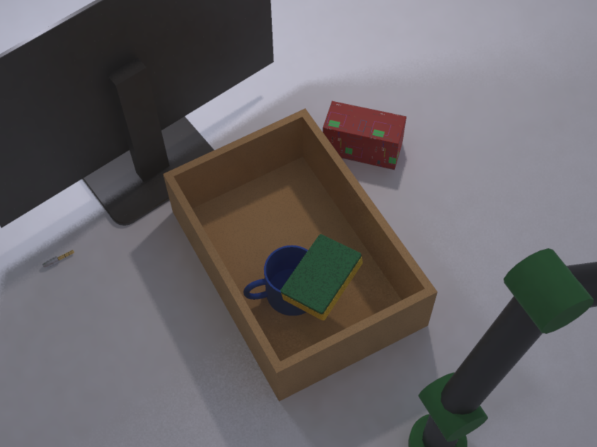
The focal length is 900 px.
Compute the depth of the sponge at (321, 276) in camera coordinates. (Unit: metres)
1.32 m

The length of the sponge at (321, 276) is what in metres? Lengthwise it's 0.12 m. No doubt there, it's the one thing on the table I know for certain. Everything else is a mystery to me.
0.12 m

